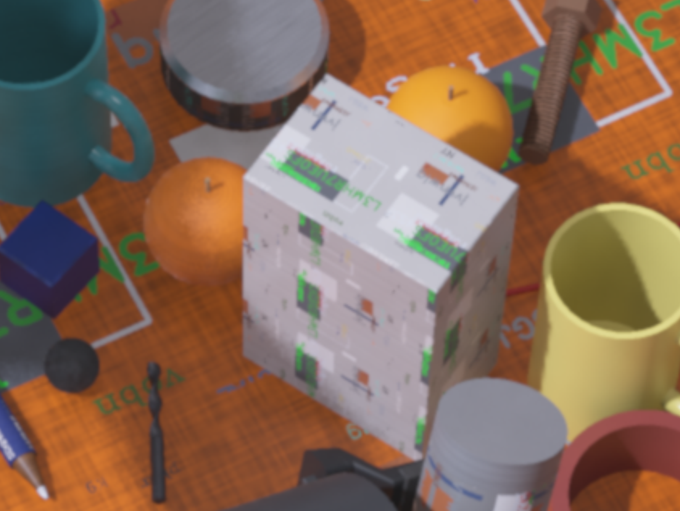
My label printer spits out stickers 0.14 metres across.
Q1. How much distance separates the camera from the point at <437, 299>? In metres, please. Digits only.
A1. 1.62

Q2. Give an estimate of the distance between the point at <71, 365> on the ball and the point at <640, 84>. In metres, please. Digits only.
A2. 0.33

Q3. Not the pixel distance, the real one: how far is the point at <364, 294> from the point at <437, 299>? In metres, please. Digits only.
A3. 0.05

